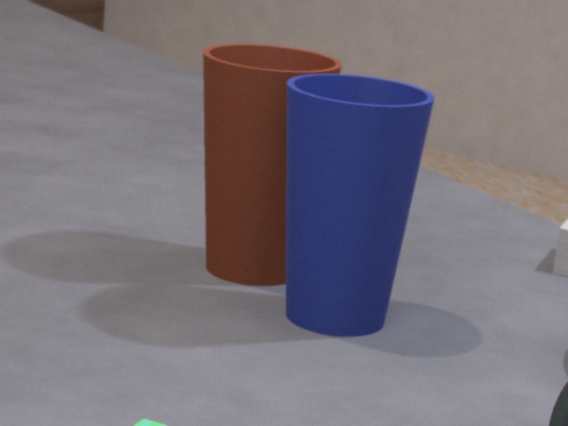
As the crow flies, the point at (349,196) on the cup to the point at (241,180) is 7.8 cm.
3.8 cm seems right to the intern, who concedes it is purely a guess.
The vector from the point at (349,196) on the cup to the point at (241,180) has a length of 7.8 cm.
